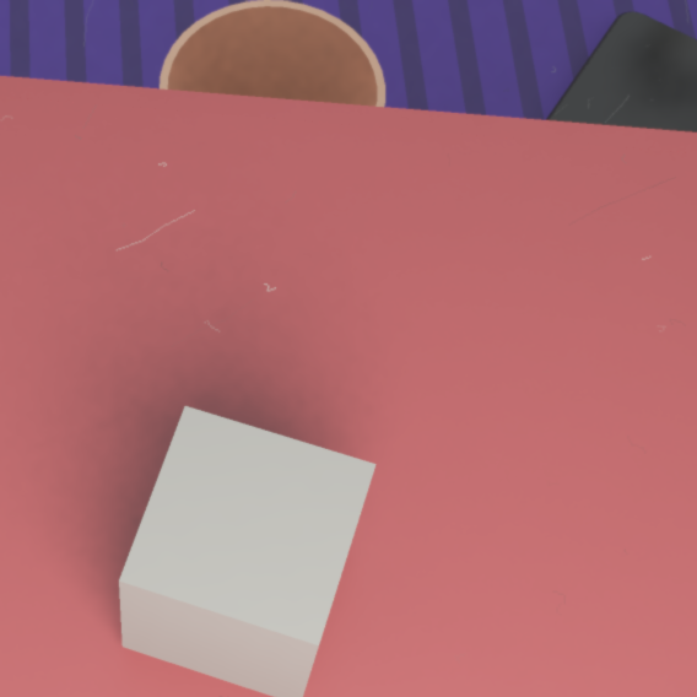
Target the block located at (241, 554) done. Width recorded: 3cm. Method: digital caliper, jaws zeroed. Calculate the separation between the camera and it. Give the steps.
Real span = 3.0 cm (your figure)
Opposite edges: (141, 522), (338, 584)
Span in pixels = √((338 − 141)² + (584 − 522)²) = 207 px
Focal length ≈ 1550 px
Depth = focal length × real span ÷ span in pixels = 1550 × 3.0 ÷ 207 = 22.5 cm
